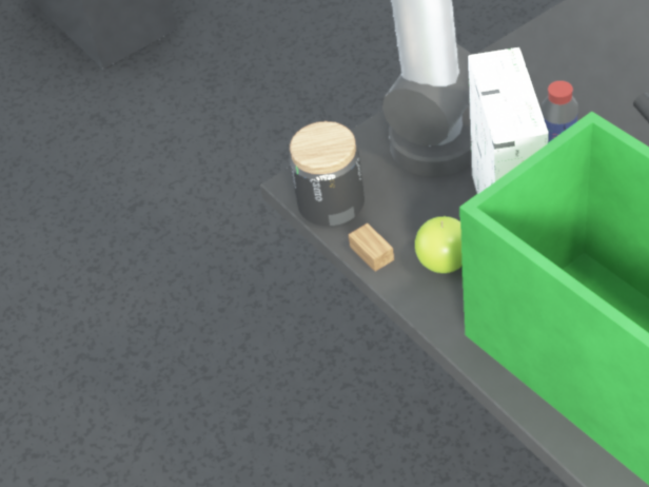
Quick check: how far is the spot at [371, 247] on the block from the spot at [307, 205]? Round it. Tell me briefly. The distance is about 0.1 m.
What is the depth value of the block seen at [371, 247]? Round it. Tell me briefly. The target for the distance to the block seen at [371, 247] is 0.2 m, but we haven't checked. Its depth is about 1.6 m.
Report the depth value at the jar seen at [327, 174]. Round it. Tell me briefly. About 1.6 m.
